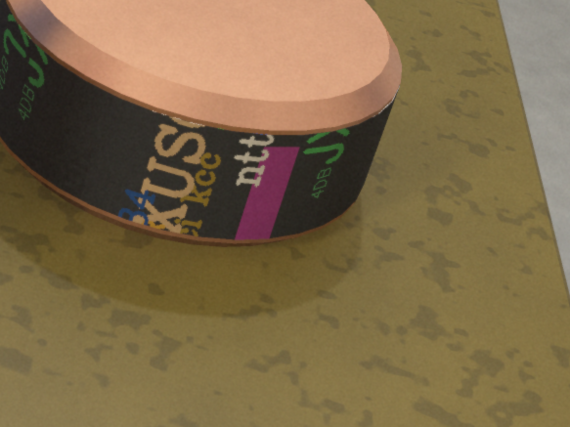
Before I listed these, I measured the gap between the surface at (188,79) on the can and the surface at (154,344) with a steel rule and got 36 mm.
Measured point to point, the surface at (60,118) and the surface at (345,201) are 45 mm apart.
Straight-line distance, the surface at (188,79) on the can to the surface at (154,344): 36 mm.
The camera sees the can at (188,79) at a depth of 214 mm.
